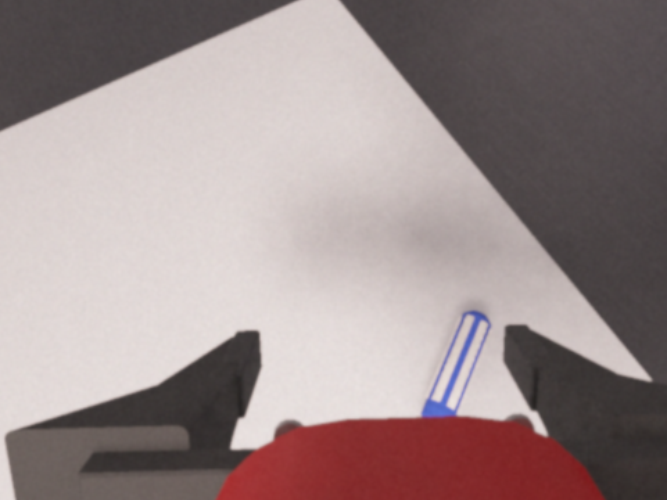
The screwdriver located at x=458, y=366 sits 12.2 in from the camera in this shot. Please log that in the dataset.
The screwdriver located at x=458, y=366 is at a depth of 12.2 in.
